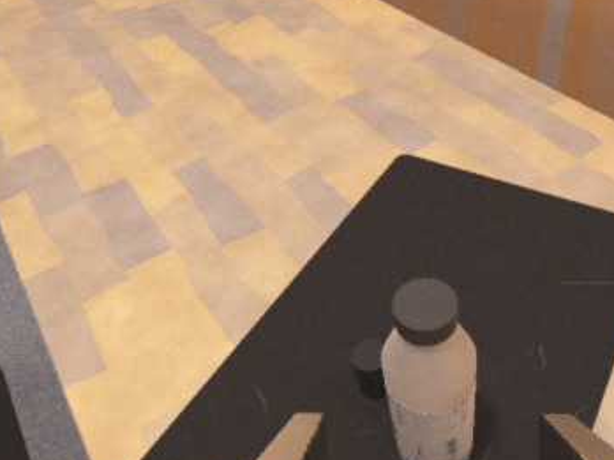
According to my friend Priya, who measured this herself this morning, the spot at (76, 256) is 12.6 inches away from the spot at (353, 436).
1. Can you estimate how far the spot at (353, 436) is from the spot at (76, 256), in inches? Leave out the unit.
12.6
